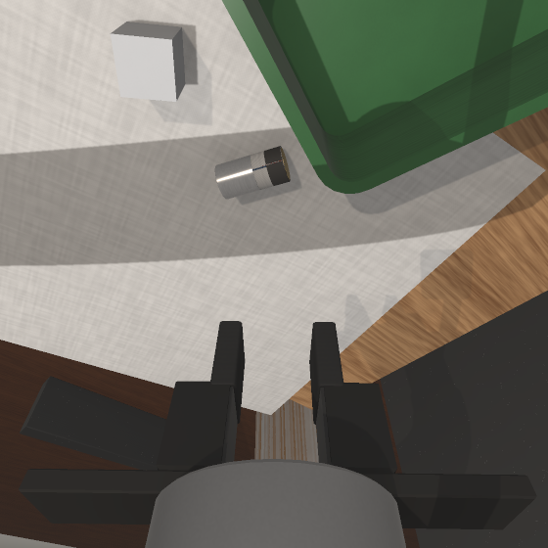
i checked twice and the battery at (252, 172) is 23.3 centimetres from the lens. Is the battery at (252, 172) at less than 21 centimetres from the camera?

nope

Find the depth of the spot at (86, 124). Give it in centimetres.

23.4 centimetres

